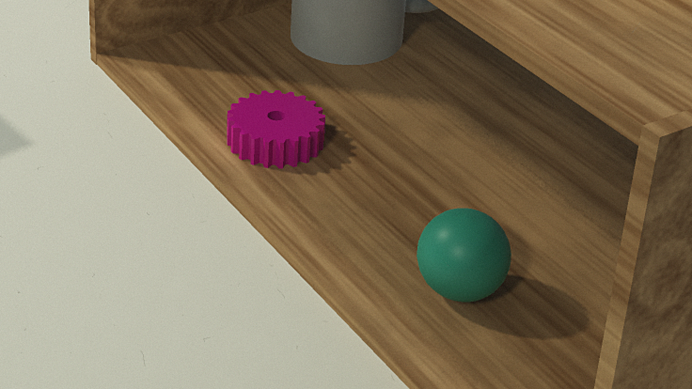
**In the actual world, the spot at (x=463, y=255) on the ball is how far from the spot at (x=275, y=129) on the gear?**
0.152 m

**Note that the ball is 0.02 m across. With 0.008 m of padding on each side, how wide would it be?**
0.036 m

